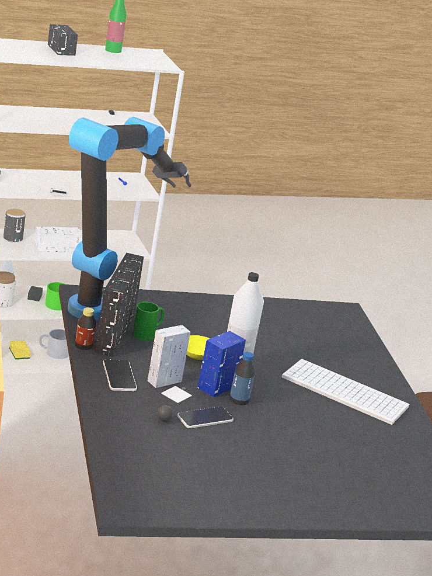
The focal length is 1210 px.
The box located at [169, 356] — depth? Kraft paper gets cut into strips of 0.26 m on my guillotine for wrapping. Around 3.4 m.
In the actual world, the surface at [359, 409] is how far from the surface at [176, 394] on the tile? roughly 0.5 m
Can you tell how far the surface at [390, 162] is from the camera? About 7.1 m from the camera.
